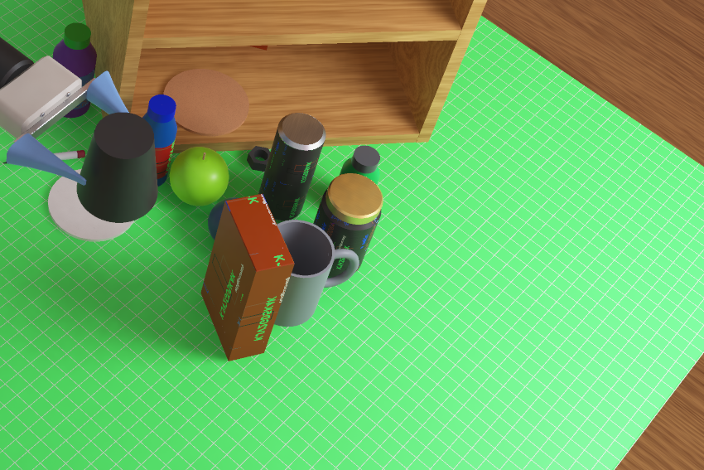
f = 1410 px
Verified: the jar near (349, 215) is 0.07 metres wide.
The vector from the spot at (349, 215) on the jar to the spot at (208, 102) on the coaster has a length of 0.31 metres.
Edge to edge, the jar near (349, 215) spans 0.07 metres.
